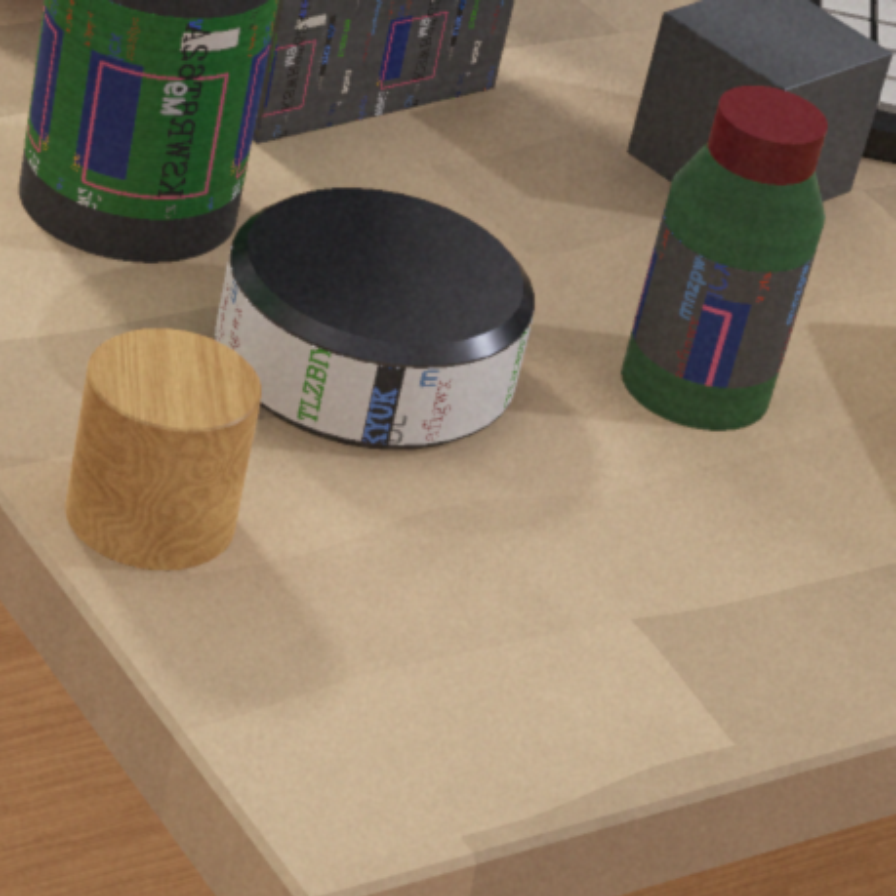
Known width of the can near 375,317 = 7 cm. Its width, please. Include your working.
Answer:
Physical size ≈ 7.0 cm, as given
No estimate is needed, so the answer is 7.0 cm.
